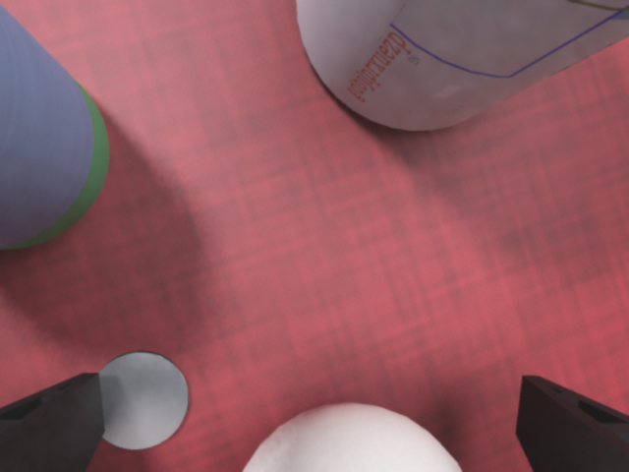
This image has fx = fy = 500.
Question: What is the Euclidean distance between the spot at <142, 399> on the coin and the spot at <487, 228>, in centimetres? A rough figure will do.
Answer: 11

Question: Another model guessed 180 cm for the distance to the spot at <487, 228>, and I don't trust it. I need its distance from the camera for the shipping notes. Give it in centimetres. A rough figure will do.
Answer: 15

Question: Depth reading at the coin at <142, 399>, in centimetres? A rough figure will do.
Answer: 13

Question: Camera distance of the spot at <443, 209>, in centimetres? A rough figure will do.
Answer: 14

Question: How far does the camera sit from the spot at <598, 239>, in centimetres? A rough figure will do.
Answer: 15

